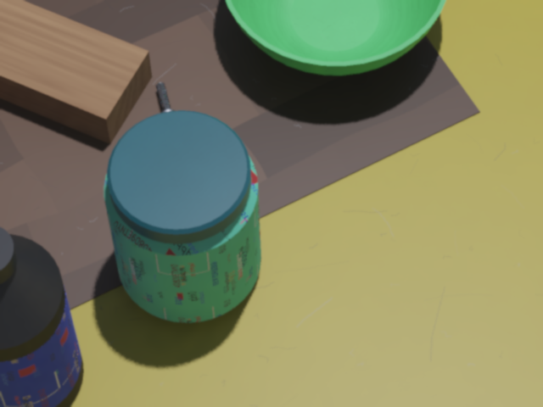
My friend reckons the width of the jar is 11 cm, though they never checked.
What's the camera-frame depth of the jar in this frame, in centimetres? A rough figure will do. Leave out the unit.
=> 99
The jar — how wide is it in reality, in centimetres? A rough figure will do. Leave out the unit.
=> 8
